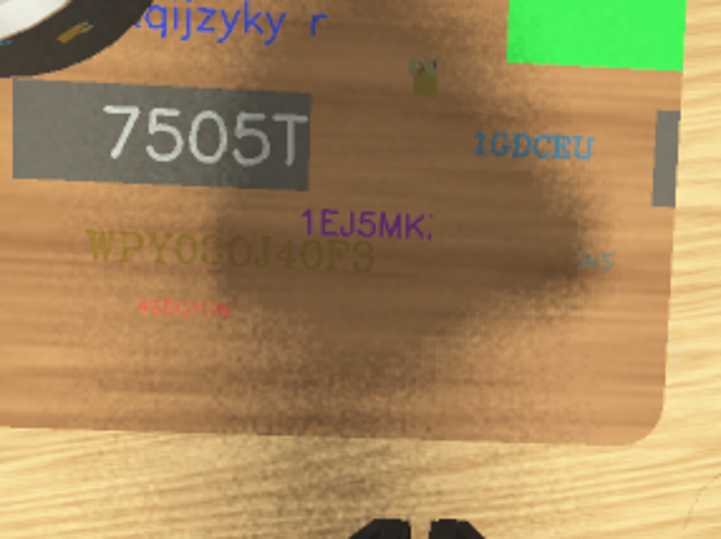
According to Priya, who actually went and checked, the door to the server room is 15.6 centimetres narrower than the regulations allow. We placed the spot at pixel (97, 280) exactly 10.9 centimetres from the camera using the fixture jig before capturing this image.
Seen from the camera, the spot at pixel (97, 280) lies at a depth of 10.9 centimetres.
